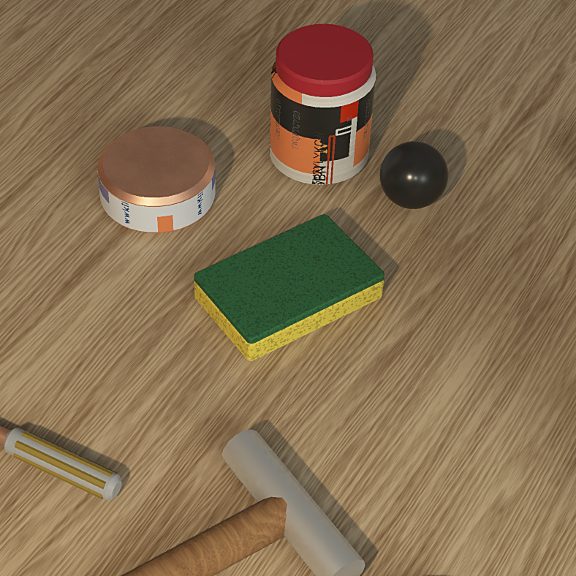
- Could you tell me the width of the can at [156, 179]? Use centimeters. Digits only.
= 8.2
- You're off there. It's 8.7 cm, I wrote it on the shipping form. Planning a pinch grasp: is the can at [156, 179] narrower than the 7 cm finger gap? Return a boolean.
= false
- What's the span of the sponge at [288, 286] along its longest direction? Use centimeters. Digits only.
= 12
